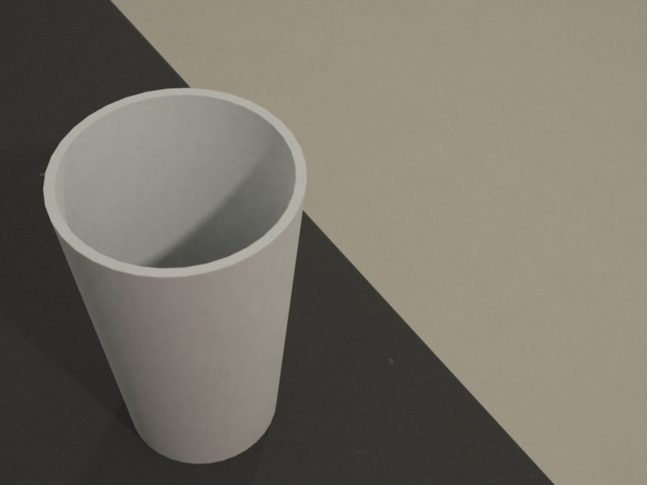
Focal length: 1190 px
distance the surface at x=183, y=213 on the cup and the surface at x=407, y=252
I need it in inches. Roughly 37.4 inches
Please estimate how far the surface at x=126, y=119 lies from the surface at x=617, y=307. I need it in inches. Roughly 39.5 inches
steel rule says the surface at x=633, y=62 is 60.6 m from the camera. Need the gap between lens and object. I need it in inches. 60.6 m can't be right. It looks like about 60.6 inches.
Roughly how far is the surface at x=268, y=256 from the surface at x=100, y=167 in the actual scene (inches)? Roughly 2.7 inches
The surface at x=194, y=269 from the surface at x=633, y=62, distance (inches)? Roughly 52.3 inches
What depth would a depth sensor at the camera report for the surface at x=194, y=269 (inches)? Roughly 12.1 inches
